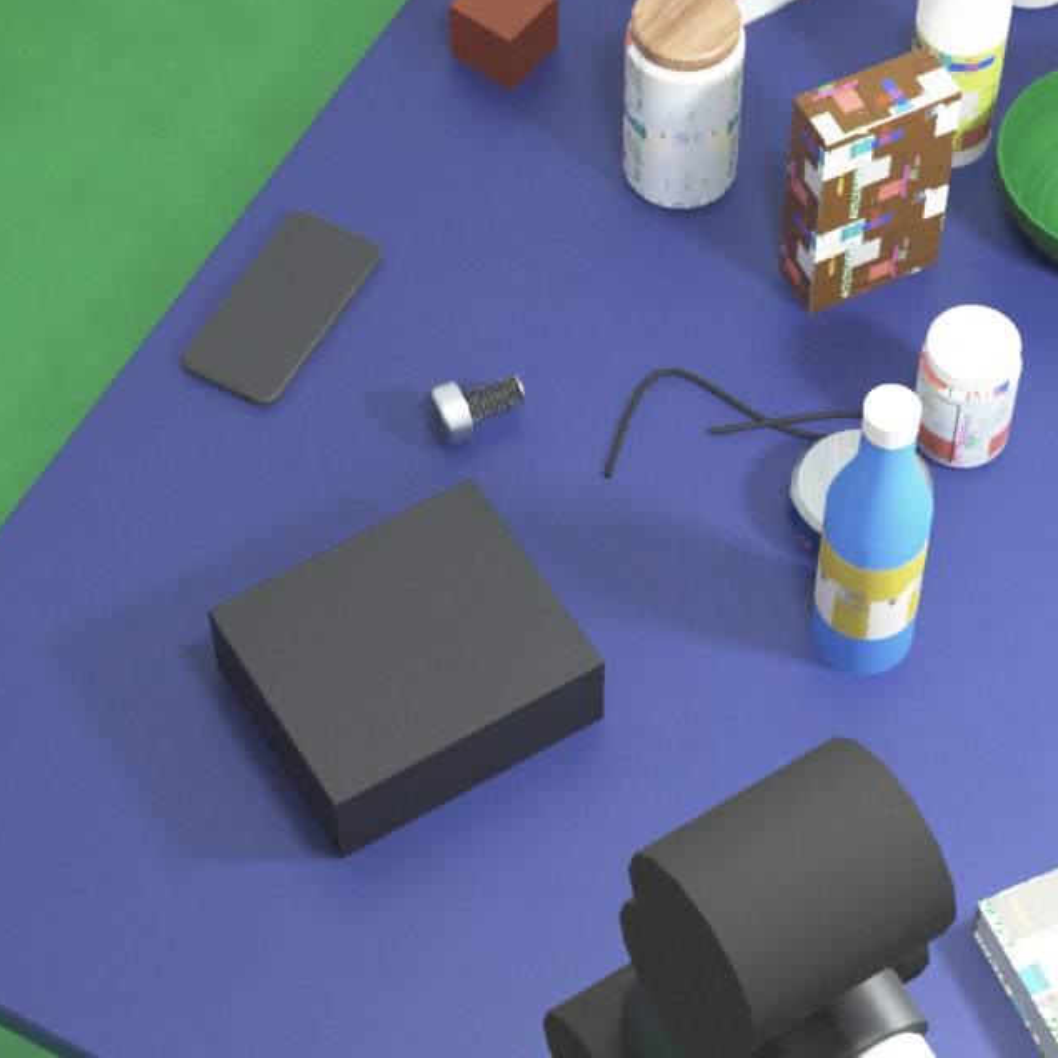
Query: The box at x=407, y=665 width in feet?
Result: 0.6 ft.
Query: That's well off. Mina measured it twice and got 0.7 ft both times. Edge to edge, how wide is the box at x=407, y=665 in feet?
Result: 0.7 ft.
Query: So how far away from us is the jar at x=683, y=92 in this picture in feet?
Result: 7.8 ft.
